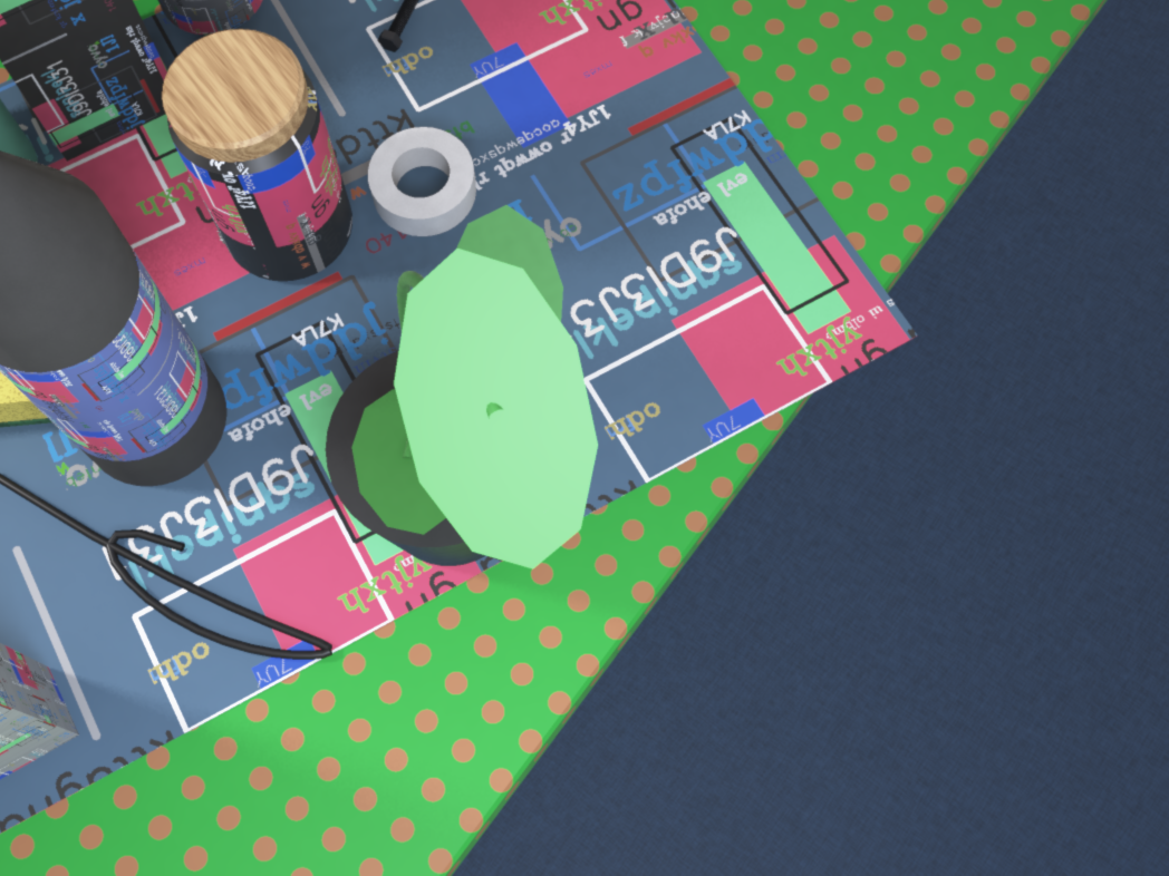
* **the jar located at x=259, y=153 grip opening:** 2.7 in
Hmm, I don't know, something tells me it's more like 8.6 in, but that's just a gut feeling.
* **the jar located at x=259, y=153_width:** 2.7 in
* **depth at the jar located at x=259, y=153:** 24 in
